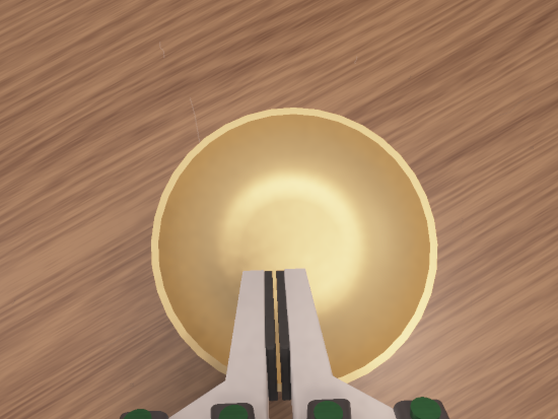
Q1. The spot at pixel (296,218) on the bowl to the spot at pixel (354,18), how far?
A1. ~4.3 inches.

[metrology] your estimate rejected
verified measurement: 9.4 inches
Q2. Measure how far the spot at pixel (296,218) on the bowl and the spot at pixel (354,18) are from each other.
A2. 9.4 inches.

